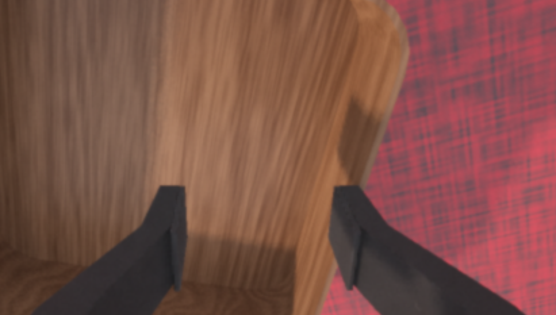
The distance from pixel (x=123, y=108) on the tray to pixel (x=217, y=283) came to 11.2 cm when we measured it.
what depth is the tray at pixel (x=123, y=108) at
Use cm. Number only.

18.5

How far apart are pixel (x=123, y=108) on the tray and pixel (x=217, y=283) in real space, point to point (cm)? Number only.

11.2

